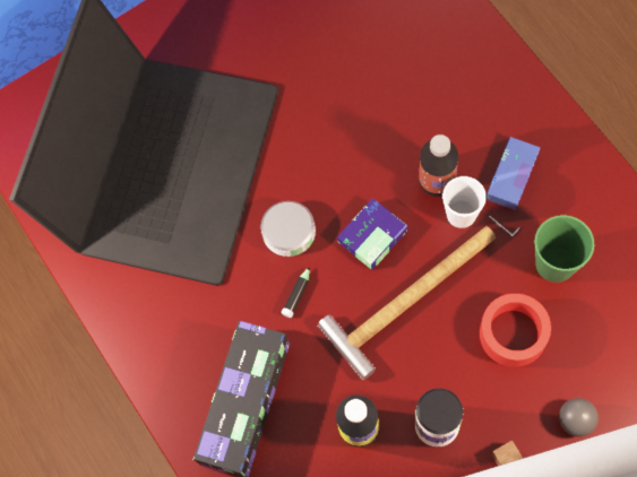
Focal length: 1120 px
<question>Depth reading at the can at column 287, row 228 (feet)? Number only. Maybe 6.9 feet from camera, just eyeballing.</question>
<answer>5.8</answer>
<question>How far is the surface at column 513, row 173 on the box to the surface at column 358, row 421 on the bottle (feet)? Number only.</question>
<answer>1.6</answer>
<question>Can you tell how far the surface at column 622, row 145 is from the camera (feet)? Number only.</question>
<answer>9.2</answer>
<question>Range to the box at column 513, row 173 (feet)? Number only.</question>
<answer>5.8</answer>
